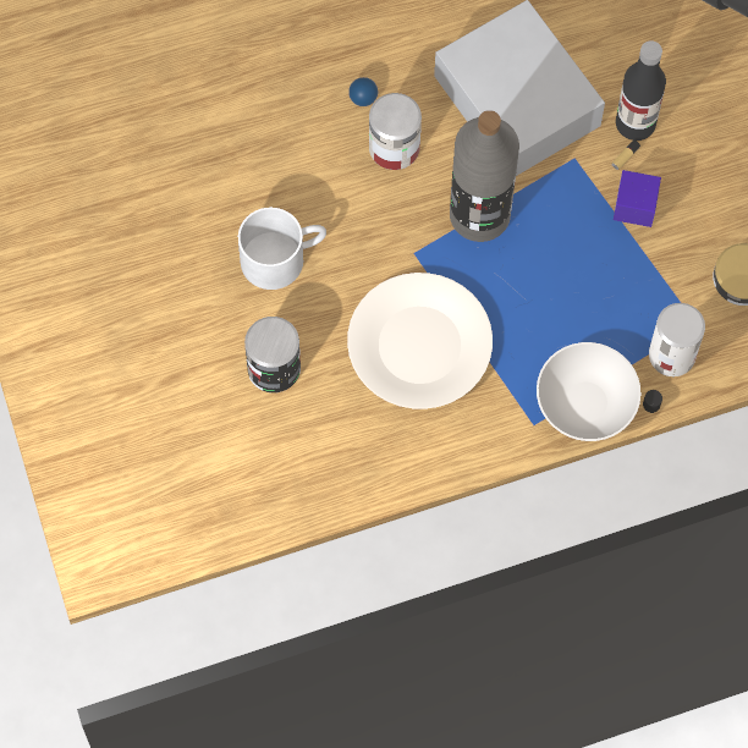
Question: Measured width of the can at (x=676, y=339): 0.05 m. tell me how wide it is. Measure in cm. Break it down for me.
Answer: Real size ≈ 5.0 cm (given)
There's nothing to calculate: the width is 5.0 cm.
